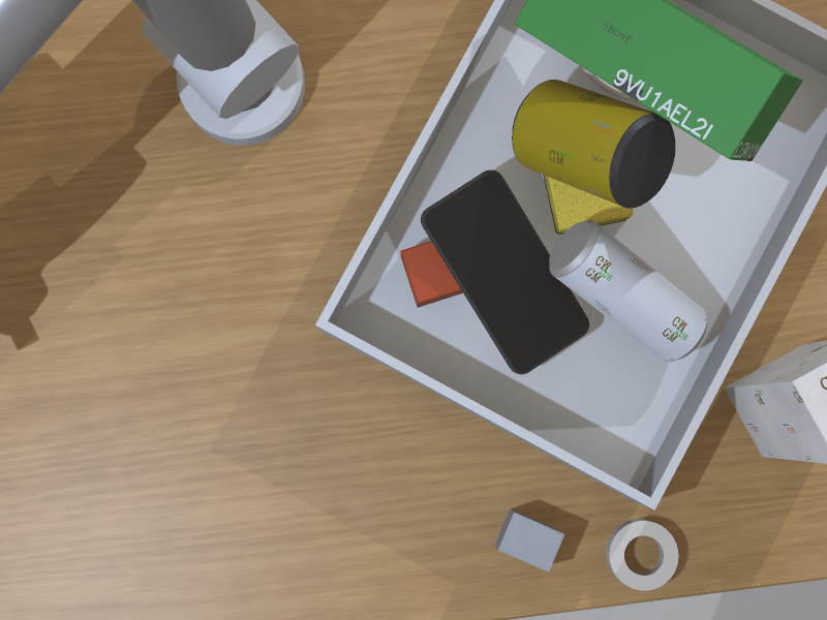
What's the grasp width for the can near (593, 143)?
The can near (593, 143): about 7.3 cm.

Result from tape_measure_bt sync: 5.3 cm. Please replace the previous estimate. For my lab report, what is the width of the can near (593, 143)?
5.3 cm

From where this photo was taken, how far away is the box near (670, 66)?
It's 75.7 cm away.

